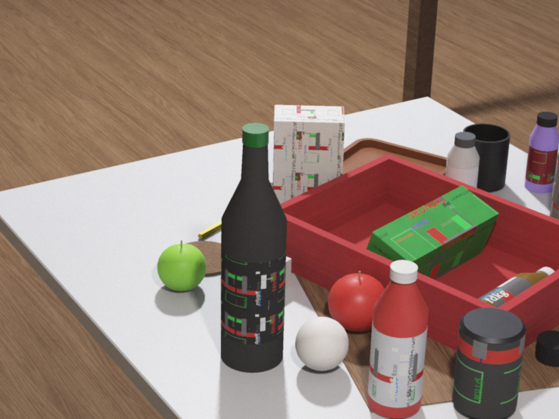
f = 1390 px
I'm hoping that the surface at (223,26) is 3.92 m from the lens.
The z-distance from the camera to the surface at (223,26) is 4.55 m.
